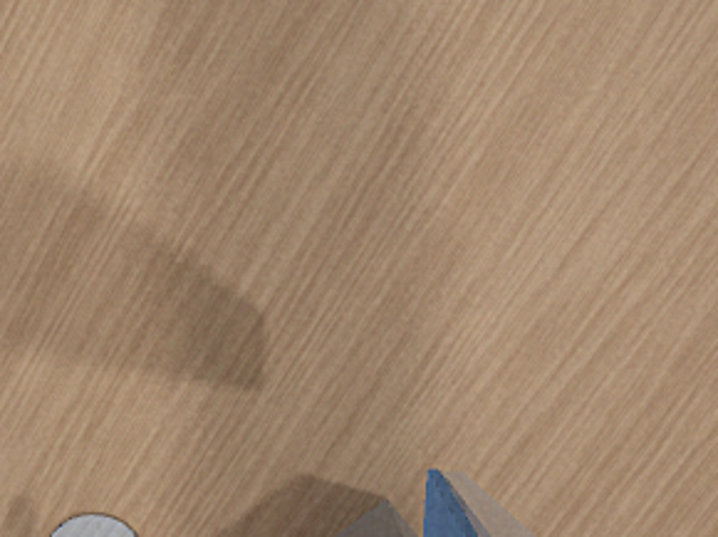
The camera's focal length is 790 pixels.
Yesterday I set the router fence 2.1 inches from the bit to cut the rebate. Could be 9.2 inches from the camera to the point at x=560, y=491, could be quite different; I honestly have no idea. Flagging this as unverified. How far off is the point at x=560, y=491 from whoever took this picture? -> 7.9 inches
